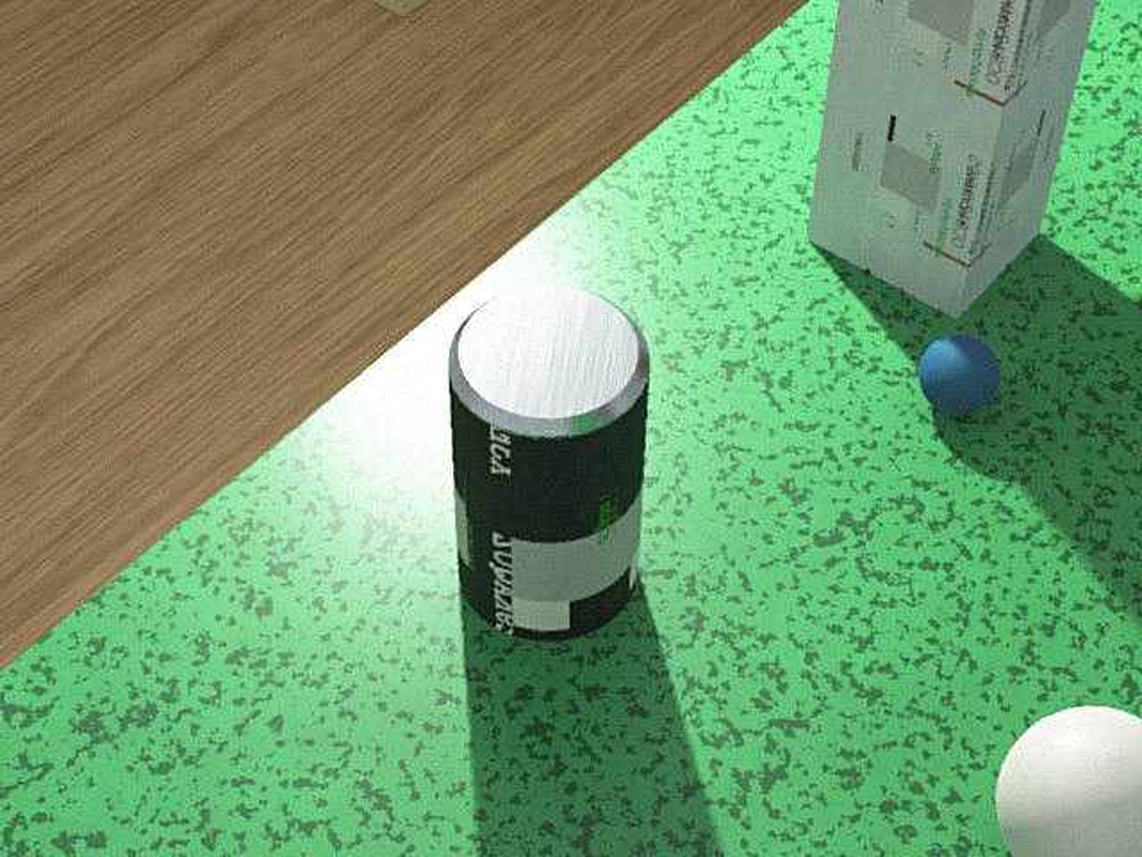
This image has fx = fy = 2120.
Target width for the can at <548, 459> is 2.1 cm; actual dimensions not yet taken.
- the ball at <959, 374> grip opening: 3 cm
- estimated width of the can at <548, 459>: 6.4 cm
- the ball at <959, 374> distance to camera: 80.8 cm
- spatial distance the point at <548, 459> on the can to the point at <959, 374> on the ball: 20.5 cm
